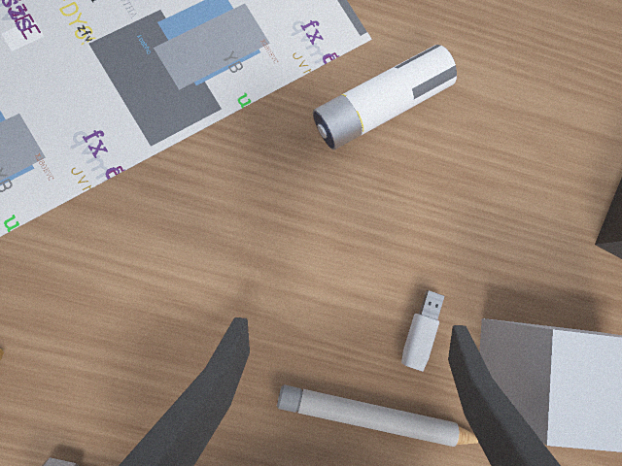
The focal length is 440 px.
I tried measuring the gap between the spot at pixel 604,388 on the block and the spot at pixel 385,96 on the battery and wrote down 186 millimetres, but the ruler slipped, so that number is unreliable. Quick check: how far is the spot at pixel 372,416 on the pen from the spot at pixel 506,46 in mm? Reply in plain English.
Straight-line distance, the spot at pixel 372,416 on the pen to the spot at pixel 506,46: 201 millimetres.
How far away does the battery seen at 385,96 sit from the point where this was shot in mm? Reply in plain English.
The z-distance from the camera to the battery seen at 385,96 is 202 millimetres.
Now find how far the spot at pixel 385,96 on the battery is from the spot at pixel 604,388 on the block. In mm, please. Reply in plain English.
Measured in 3D, the distance from the spot at pixel 604,388 on the block to the spot at pixel 385,96 on the battery is 147 millimetres.
